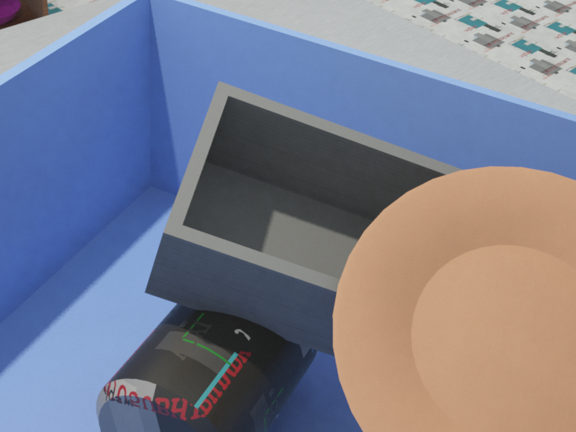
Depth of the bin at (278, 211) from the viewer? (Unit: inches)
21.6
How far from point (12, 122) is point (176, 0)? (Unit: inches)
6
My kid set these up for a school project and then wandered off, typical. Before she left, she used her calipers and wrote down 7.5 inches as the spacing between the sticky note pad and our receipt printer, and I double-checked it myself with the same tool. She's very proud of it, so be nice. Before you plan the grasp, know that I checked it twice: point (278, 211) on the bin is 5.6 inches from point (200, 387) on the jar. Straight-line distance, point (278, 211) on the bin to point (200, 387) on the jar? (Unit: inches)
5.6
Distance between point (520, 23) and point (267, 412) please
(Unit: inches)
104.1
